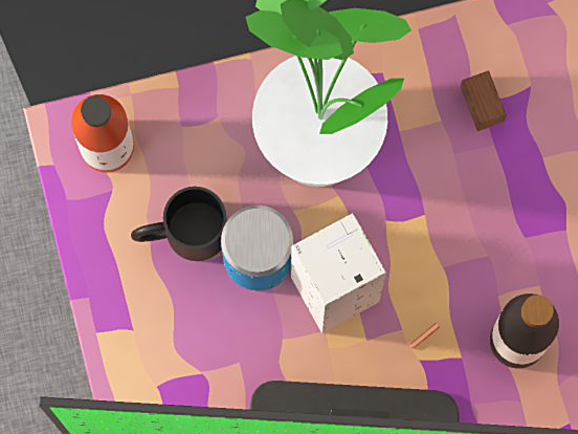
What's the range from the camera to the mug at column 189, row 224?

about 2.92 m

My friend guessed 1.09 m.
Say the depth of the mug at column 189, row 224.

about 2.92 m

